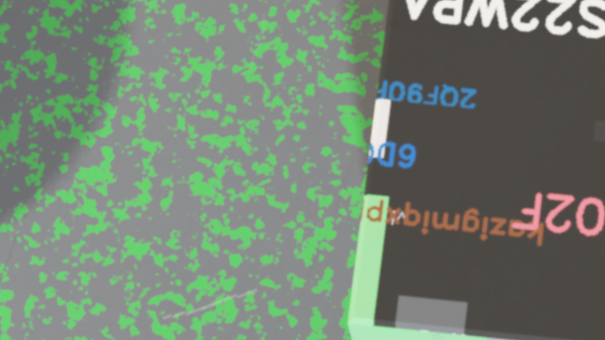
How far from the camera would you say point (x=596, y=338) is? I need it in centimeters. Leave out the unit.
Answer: 49
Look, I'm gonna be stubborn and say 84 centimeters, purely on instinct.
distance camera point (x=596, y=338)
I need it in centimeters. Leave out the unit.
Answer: 49
